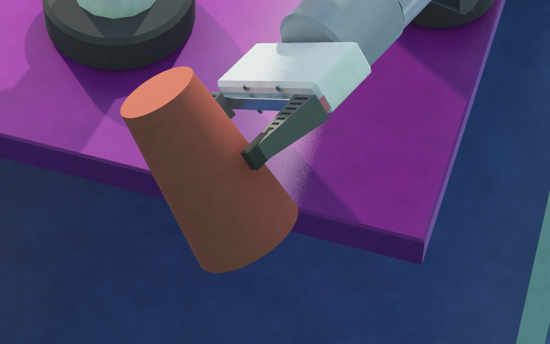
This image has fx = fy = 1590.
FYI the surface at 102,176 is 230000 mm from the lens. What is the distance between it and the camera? It looks closer to 1190 mm, so I'd double-check that 230000 mm.
